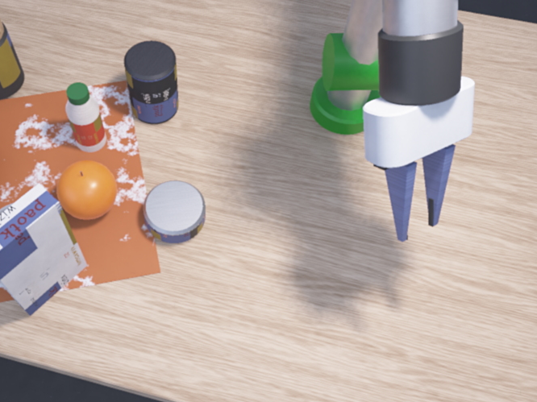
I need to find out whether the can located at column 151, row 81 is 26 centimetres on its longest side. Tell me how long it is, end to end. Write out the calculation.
Depth ≈ 86.0 cm
Edges: (148, 40), (153, 124)
Size in the image = √((153 - 148)² + (124 - 40)²) = 84 px
Focal length ≈ 590 px
True size = depth × size in the image / focal length = 86.0 × 84 / 590 = 12.2 cm
